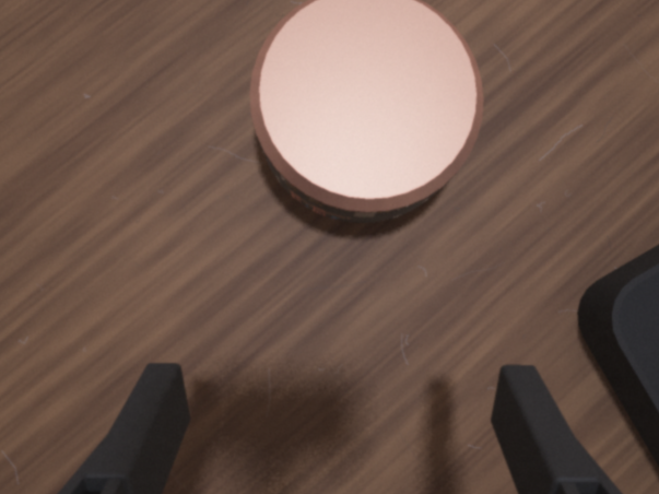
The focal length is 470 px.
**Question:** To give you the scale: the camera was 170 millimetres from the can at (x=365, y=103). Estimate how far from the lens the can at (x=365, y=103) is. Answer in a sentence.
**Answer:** I'll go with the given 170 millimetres.

